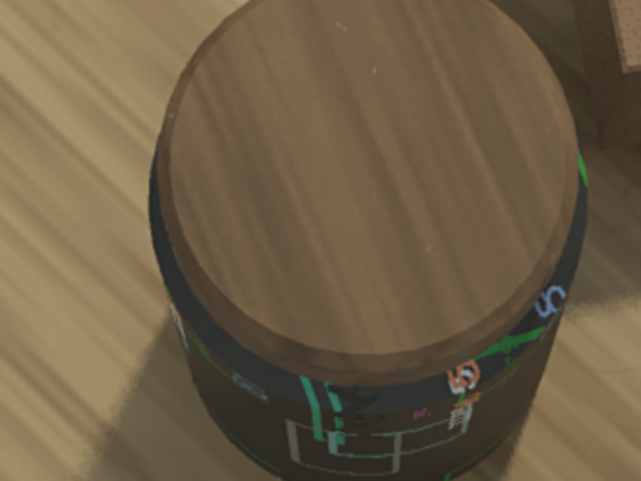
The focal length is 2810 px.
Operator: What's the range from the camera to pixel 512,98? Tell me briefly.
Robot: Maybe 40 cm.
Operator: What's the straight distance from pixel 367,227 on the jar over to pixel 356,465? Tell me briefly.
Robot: approx 7 cm
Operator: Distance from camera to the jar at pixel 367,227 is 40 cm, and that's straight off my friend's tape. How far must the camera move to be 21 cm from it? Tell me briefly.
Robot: That would be 19 cm.
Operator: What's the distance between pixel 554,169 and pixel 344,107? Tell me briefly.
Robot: It comes to 3 cm.
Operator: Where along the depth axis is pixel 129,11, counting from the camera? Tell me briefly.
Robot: The depth is 52 cm.
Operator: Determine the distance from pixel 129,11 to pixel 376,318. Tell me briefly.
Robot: It comes to 14 cm.
